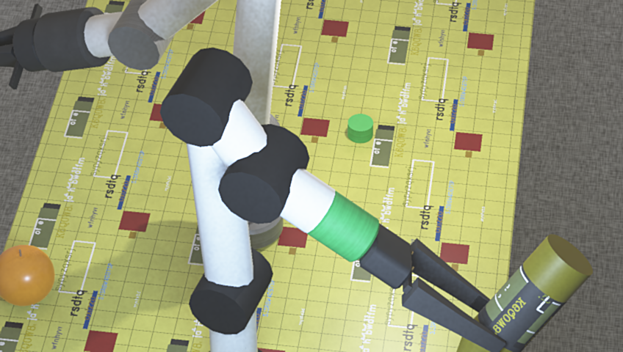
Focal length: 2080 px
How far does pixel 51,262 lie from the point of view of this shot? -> It's 2.5 m away.
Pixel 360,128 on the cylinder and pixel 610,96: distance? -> Around 1.33 m.
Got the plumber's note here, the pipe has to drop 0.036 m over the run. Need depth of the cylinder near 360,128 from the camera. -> 2.71 m.
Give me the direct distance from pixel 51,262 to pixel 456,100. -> approx 0.61 m
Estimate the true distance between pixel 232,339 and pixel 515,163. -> Roughly 0.55 m.
